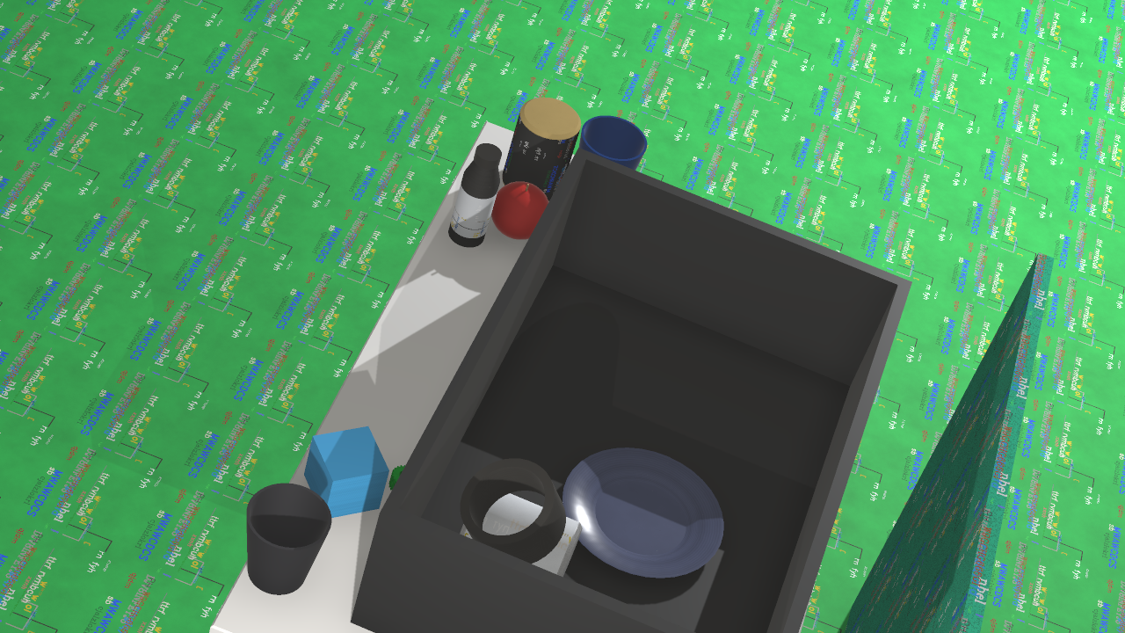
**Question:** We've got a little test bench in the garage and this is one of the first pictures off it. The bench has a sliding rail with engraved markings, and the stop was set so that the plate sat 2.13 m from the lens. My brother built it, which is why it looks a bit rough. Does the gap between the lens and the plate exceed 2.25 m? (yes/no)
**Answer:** no

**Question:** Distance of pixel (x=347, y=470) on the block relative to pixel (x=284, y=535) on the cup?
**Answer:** approximately 0.08 m

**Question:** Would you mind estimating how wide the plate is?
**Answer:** approximately 0.16 m

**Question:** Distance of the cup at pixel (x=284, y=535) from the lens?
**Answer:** approximately 1.99 m

